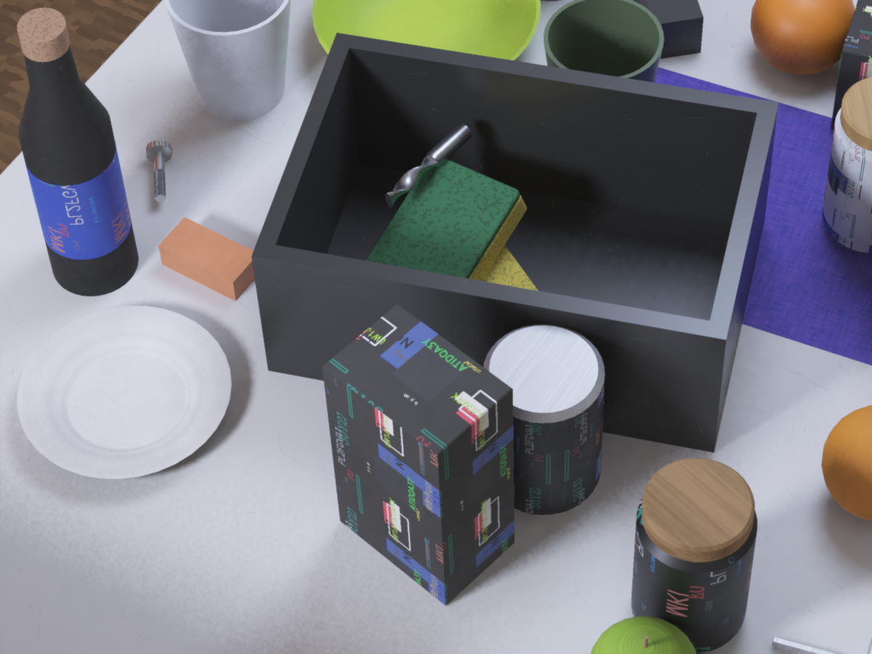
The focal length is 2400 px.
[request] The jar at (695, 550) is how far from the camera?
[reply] 1.36 m
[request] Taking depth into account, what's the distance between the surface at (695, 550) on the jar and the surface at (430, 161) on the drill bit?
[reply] 0.37 m
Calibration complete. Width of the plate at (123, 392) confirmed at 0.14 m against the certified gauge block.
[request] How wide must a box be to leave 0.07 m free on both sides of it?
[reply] 0.28 m
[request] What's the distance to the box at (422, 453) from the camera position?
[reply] 1.37 m
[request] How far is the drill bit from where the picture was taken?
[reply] 1.61 m
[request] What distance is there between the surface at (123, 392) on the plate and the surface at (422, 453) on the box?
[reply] 0.3 m
